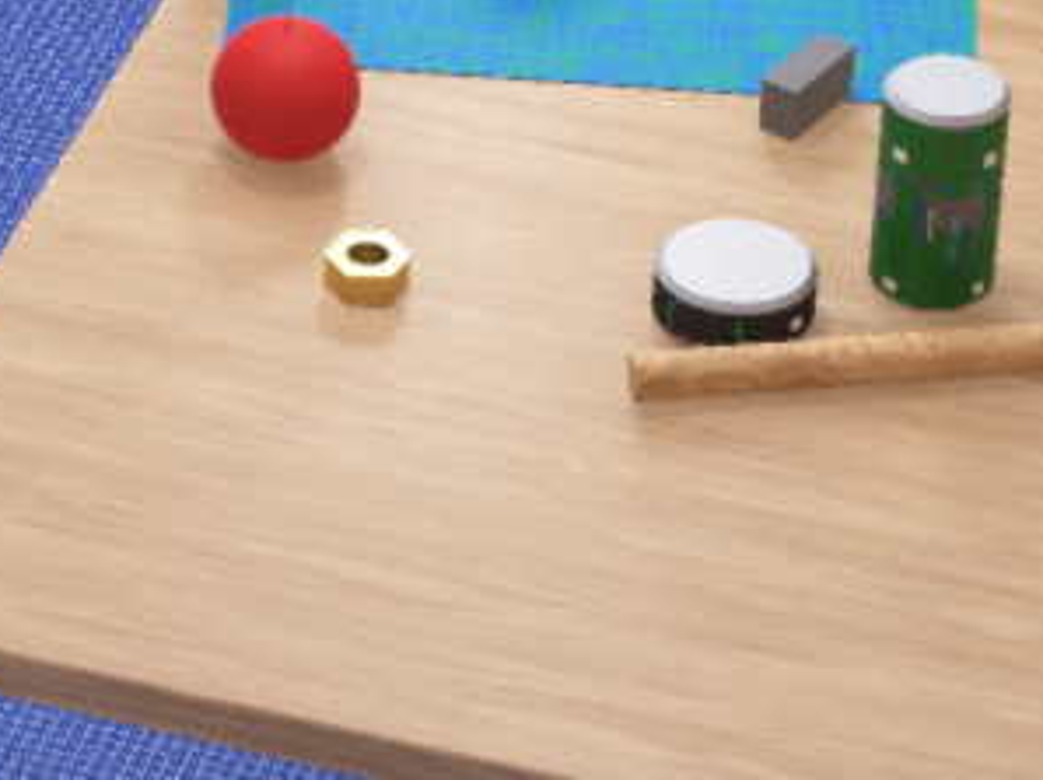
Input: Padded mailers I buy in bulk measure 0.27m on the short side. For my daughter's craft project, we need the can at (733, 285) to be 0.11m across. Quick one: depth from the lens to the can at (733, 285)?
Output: Somewhere near 4.82m.
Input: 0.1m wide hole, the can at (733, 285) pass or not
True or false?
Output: True
